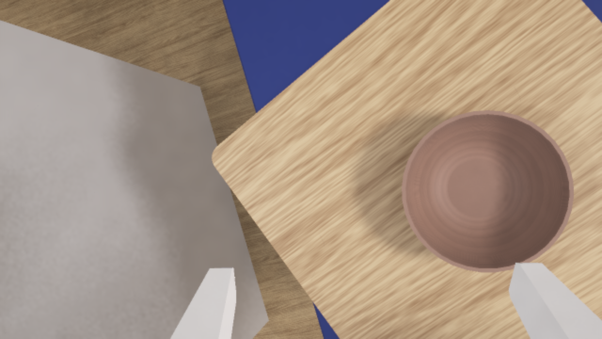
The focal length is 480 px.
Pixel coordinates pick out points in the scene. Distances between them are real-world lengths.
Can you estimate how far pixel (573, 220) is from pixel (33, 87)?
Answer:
680 millimeters
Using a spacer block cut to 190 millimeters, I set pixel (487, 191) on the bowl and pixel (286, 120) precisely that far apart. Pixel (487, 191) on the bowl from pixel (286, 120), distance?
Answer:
190 millimeters
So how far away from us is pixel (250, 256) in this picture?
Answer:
1222 millimeters
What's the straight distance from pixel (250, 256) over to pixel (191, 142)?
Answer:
331 millimeters
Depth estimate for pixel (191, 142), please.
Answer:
1094 millimeters
